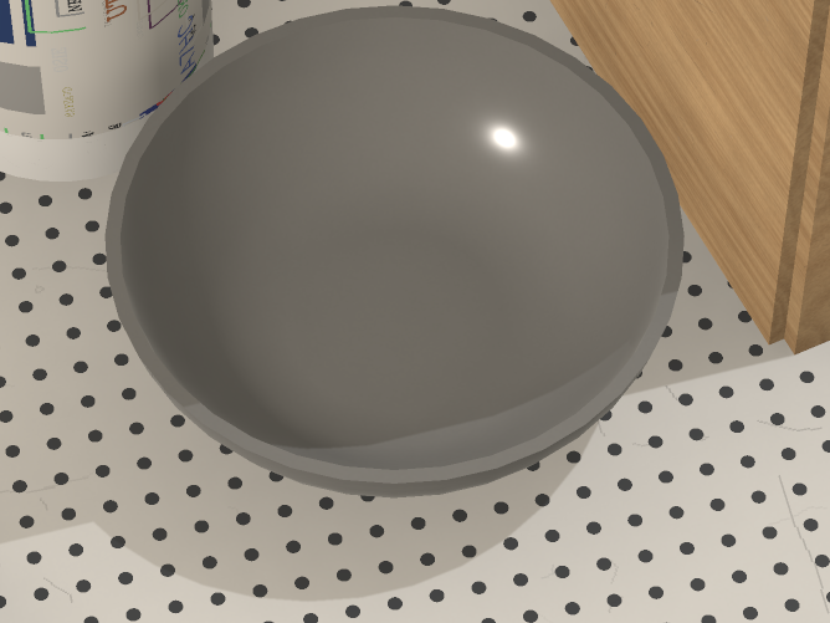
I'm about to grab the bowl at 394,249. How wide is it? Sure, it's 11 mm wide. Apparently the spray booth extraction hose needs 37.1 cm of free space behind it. I think there's been a mix-up: it looks like 11.3 cm, not 11 mm.
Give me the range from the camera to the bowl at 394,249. 89 cm.
